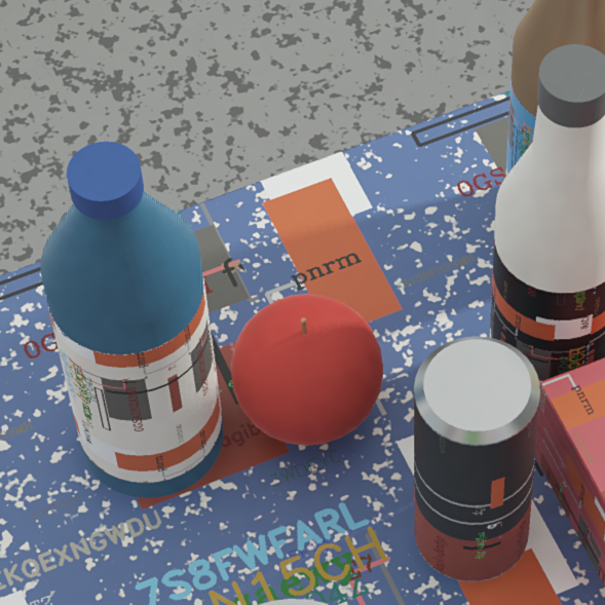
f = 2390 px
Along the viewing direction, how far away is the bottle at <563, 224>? The z-distance from the camera to the bottle at <563, 224> is 1018mm.
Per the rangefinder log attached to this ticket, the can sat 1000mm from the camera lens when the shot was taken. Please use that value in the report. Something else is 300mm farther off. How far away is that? It works out to 1300mm.
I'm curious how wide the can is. In reality, the can is 52mm wide.
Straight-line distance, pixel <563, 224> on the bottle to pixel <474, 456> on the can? The distance from pixel <563, 224> on the bottle to pixel <474, 456> on the can is 107mm.
